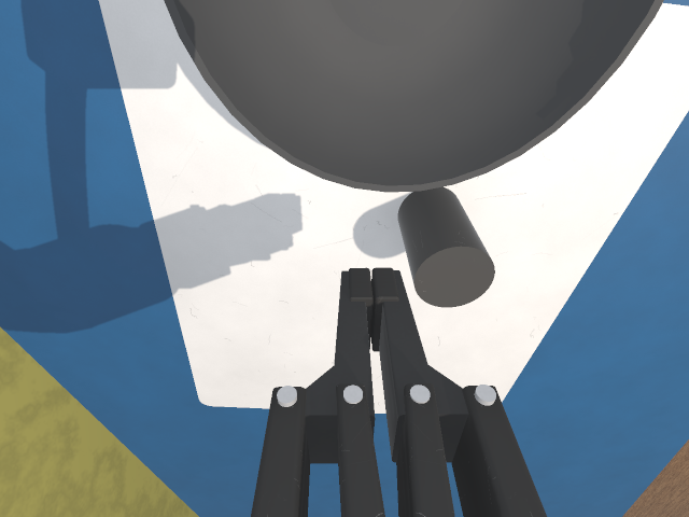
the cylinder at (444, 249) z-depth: 162 mm.
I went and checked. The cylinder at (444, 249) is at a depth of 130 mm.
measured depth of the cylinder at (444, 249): 130 mm.
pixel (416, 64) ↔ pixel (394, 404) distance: 119 mm.
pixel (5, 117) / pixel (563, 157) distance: 235 mm.
